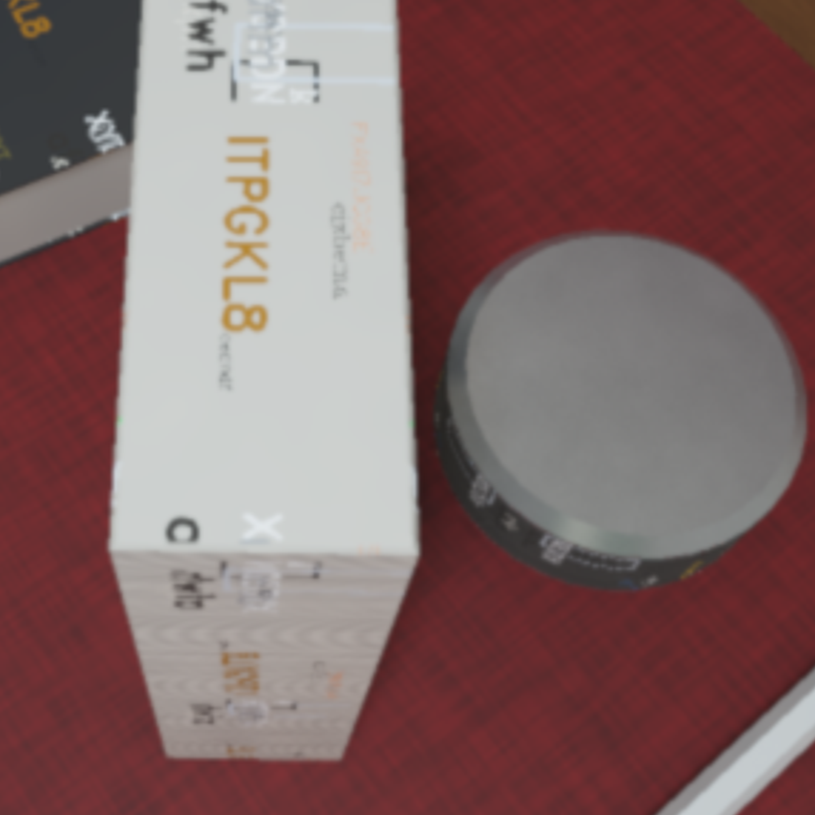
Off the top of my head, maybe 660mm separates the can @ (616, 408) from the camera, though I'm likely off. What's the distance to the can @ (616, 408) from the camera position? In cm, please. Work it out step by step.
True span ≈ 8.2 cm
Endpoints: (455, 330), (779, 492)
Span in the image = √((779 - 455)² + (492 - 330)²) = 362 px
Focal length ≈ 1410 px
Depth = focal length · true span / span in the image = 1410 · 8.2 / 362 = 31.9 cm
